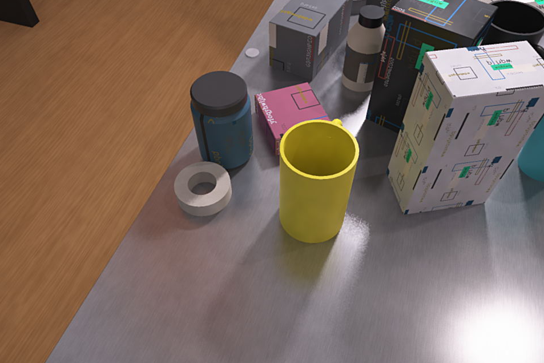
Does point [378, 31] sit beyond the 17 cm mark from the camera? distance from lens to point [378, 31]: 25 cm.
yes
